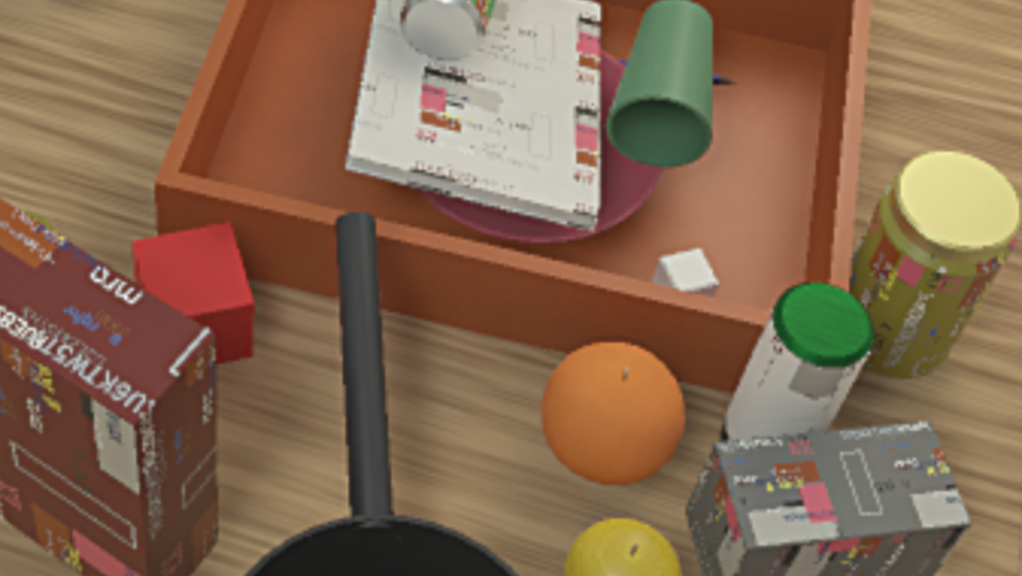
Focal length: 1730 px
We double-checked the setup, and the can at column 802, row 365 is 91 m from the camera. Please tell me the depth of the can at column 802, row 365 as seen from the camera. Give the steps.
91 m can't be right, so I'll go by the picture.
Actual size ≈ 5.0 cm
Opposite edges: (753, 352), (845, 392)
Size in pixels = √((845 - 753)² + (392 - 352)²) = 100 px
Distance from the camera = focal length × actual size / size in pixels = 1730 × 5.0 / 100 = 86.5 cm
